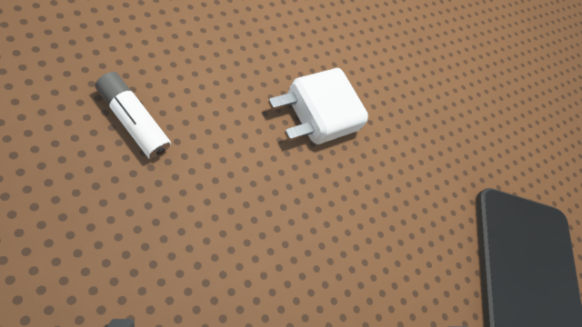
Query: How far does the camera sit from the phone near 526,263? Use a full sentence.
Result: Measured from the camera, the phone near 526,263 is 31 cm away.
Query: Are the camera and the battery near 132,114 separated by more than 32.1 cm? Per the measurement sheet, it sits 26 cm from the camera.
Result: No
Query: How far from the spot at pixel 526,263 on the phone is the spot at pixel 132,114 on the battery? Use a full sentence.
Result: A string stretched from the spot at pixel 132,114 on the battery to the spot at pixel 526,263 on the phone would measure 25.9 cm.
